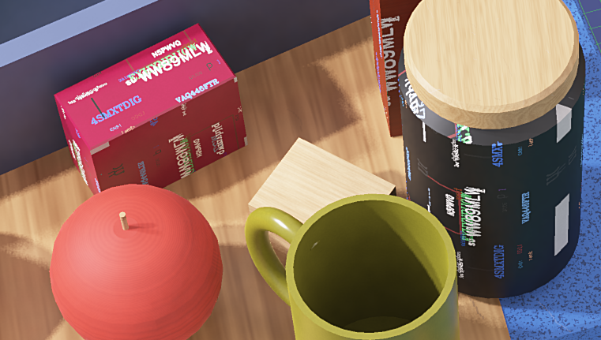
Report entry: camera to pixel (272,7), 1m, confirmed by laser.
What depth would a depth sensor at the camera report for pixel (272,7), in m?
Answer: 1m
